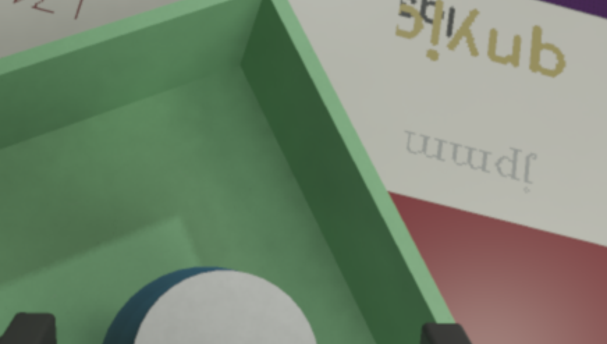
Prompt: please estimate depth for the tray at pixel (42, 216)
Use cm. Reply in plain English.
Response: About 20 centimetres.

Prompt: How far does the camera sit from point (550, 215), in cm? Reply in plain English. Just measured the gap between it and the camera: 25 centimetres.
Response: 25 centimetres.

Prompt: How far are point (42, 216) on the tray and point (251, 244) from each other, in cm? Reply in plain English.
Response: I get 6 centimetres.

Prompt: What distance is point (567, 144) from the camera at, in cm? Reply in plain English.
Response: 26 centimetres from the camera.

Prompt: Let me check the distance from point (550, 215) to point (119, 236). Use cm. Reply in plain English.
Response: I get 14 centimetres.

